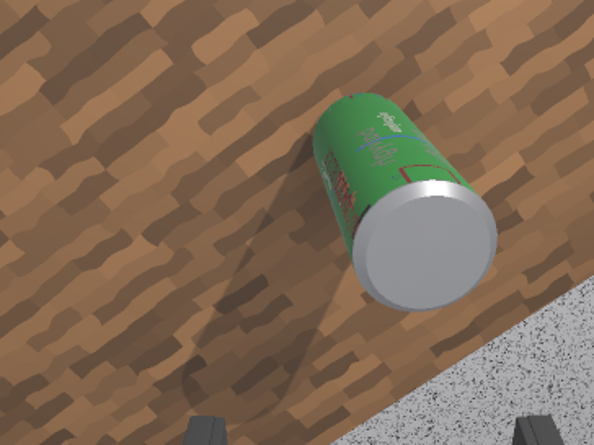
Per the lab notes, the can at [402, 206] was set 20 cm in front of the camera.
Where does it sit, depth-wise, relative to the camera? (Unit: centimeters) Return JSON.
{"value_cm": 20}

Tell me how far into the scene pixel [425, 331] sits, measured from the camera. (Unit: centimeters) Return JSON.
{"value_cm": 37.4}

